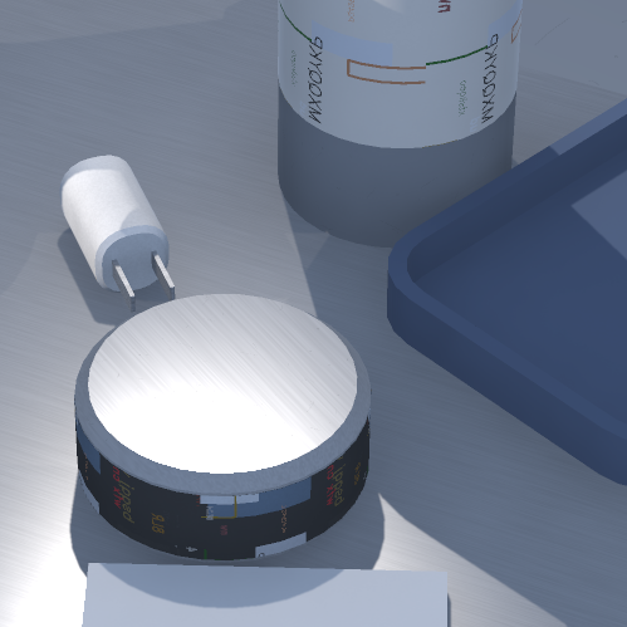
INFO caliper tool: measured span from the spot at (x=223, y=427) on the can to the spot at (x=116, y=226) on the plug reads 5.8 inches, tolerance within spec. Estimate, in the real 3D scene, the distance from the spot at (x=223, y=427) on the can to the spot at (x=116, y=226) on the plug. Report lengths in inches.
5.8 inches
